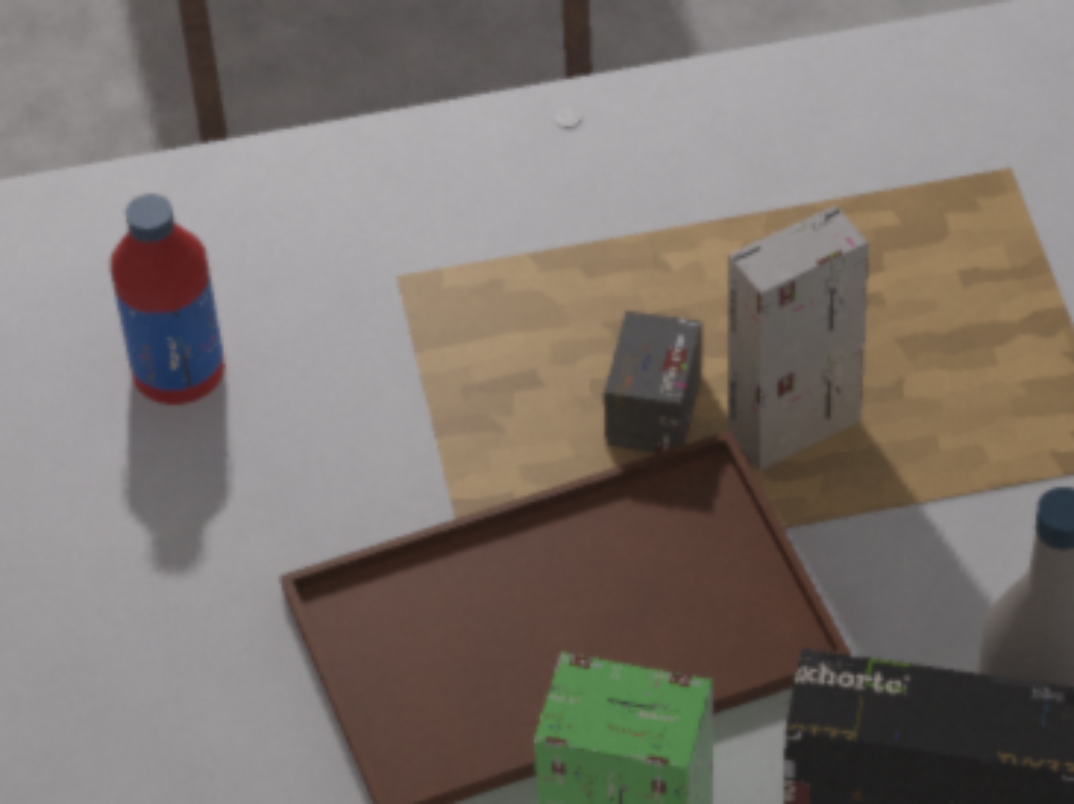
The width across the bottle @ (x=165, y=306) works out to 0.06m.
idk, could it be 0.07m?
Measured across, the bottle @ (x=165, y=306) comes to 0.06m.
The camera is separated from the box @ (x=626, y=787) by 2.01m.
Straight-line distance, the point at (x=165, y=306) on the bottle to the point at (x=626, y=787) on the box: 0.5m.
